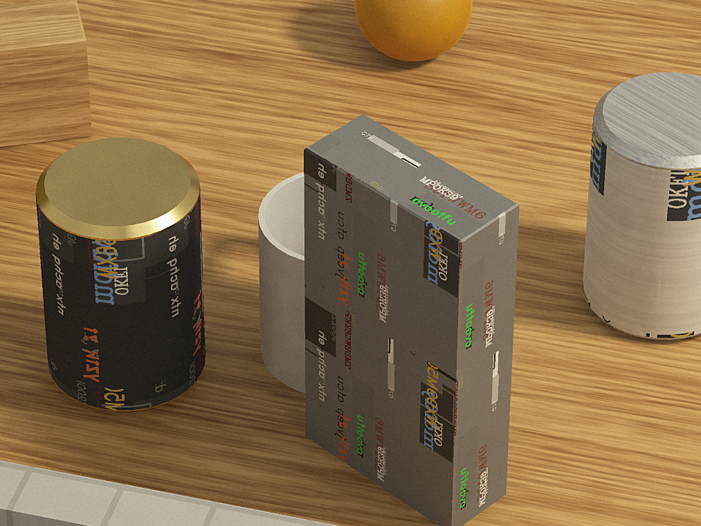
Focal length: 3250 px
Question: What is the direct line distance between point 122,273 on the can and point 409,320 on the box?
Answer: 14cm

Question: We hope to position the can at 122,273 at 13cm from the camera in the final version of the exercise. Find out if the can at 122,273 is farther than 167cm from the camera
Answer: no

